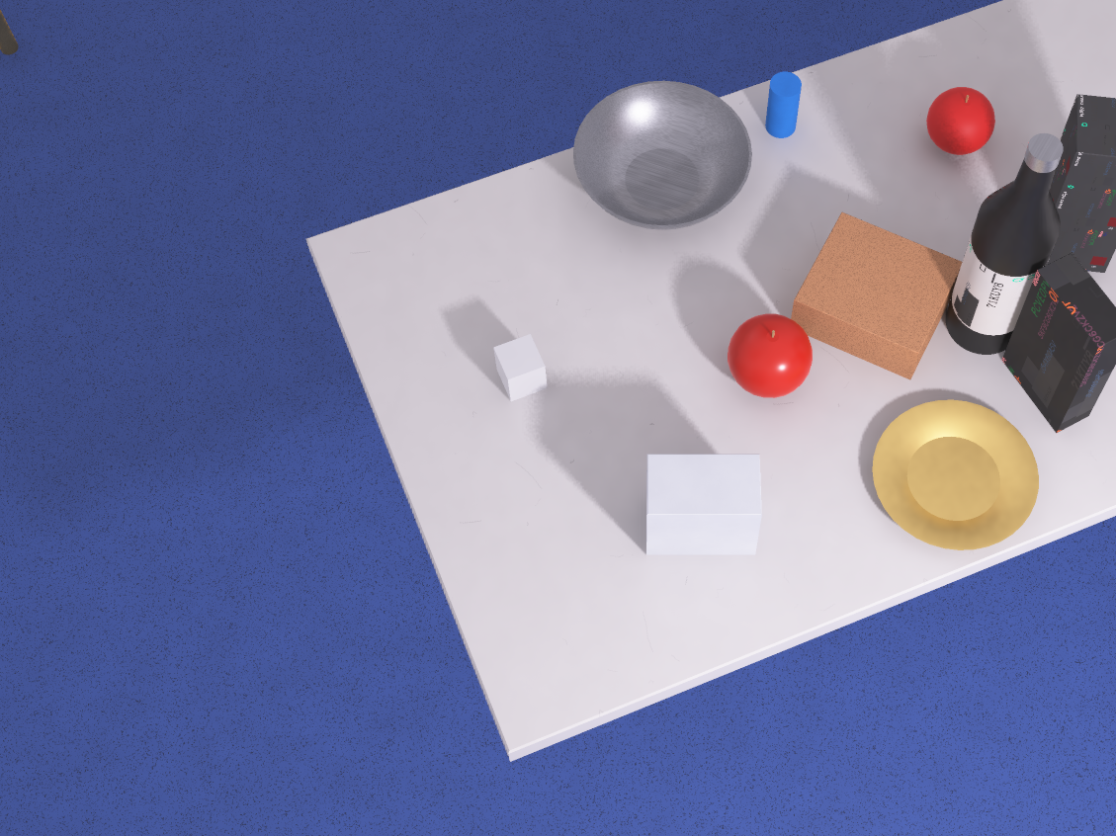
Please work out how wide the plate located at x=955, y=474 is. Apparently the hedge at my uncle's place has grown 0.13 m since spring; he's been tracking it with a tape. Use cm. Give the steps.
Distance ≈ 165.3 cm
Edges: (873, 475), (1038, 475)
Size in pixels = 1038 − 873 = 165 px
Focal length ≈ 1710 px
Physical size = distance × size in pixels ÷ focal length = 165.3 × 165 ÷ 1710 = 16.0 cm
